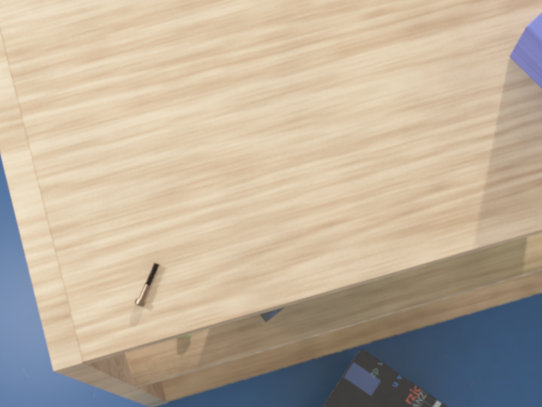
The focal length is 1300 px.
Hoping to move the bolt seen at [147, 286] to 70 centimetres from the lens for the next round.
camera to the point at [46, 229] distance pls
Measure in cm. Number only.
58.7
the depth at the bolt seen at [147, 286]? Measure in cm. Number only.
57.8
